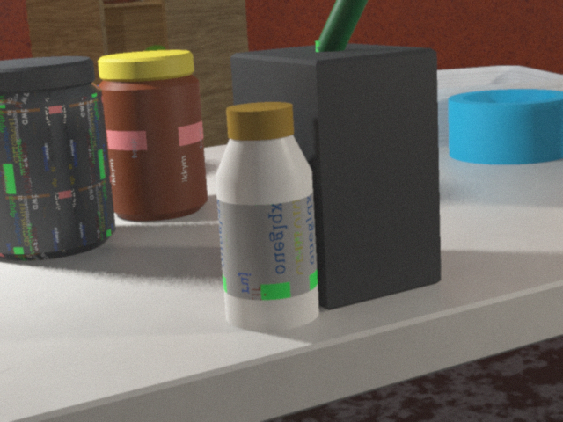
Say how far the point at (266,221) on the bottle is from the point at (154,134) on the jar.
~23 cm
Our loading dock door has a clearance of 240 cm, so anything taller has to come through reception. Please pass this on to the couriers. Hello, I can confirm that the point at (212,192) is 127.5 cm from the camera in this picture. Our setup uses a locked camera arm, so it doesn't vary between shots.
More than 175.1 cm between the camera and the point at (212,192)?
no
